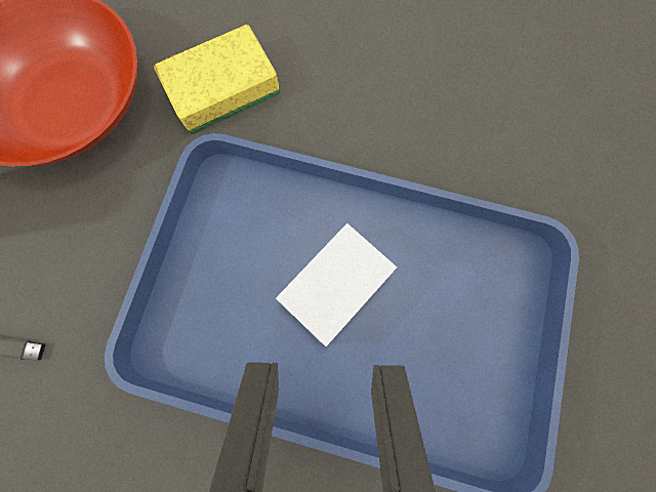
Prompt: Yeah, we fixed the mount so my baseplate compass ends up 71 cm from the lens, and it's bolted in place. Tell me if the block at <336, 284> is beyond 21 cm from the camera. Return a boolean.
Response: True

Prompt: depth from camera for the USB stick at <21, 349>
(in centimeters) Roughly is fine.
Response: Approximately 27 cm.

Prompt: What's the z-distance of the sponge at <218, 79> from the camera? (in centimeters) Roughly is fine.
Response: Approximately 29 cm.

